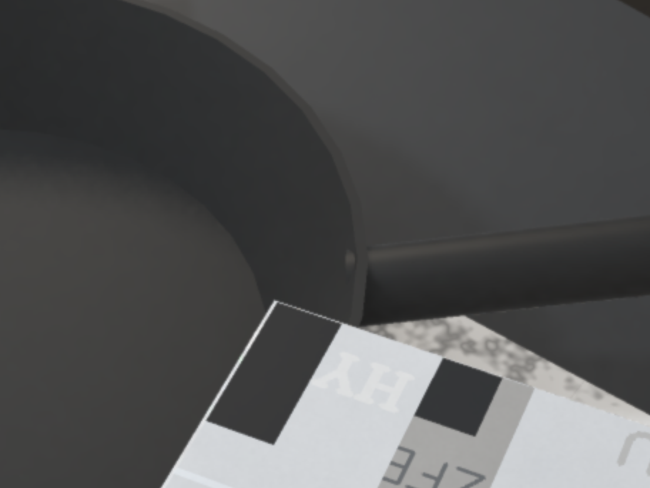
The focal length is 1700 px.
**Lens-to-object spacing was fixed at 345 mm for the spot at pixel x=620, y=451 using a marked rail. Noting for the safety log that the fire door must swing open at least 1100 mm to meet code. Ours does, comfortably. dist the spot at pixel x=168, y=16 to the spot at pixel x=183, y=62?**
18 mm

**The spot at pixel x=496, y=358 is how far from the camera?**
623 mm

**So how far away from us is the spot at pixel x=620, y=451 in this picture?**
345 mm

